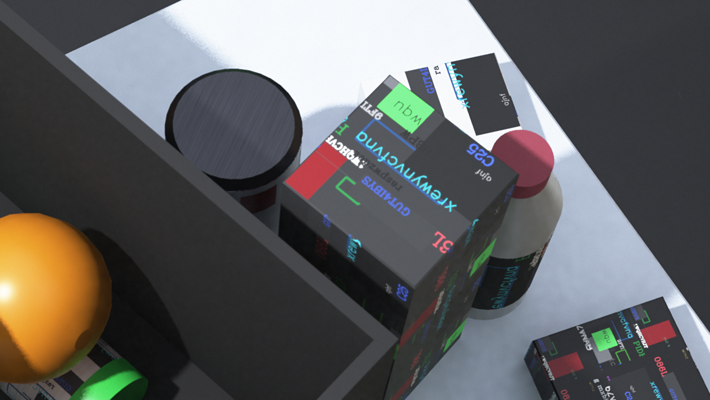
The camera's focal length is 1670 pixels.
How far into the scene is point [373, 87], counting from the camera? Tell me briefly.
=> Measured from the camera, point [373, 87] is 91.8 centimeters away.
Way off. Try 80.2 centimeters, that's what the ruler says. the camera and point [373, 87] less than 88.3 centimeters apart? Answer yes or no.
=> Yes
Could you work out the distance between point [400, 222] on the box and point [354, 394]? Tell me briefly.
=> The 3D distance between point [400, 222] on the box and point [354, 394] comes to 7.2 centimeters.
